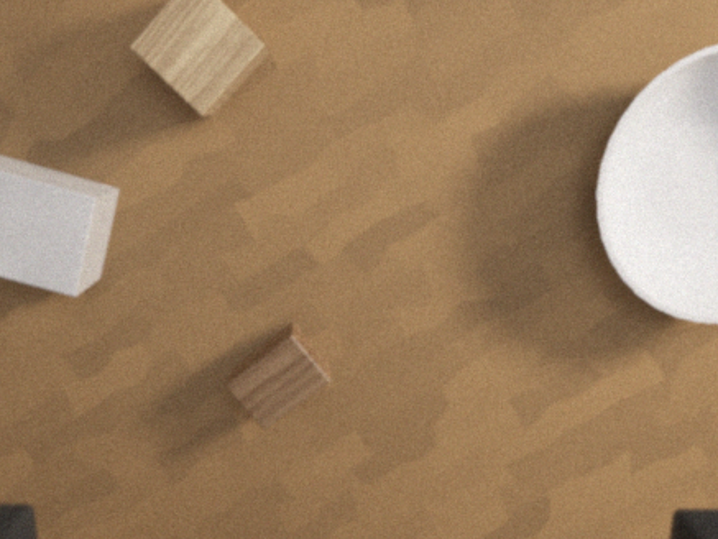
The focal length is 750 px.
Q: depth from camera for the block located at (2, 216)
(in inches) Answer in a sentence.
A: The camera is separated from the block located at (2, 216) by 14 inches.
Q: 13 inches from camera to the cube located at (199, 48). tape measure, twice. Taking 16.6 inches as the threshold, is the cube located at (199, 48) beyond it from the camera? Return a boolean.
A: False
